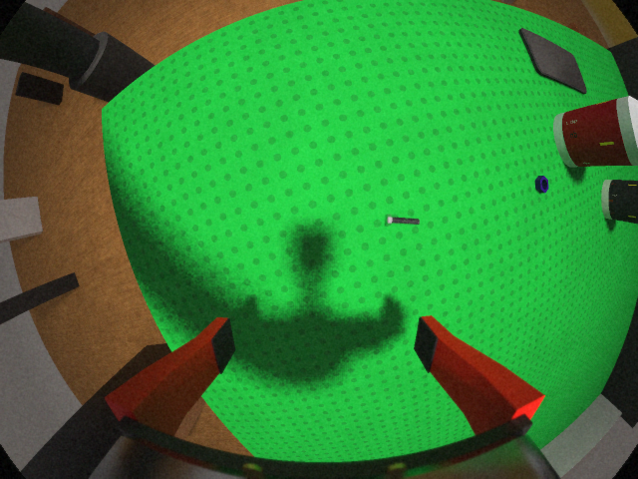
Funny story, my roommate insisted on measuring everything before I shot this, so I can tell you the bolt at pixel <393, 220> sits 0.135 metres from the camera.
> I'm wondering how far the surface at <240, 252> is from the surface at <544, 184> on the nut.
0.243 metres
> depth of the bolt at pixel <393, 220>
It's 0.135 metres away.
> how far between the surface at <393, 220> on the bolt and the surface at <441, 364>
I get 0.087 metres.
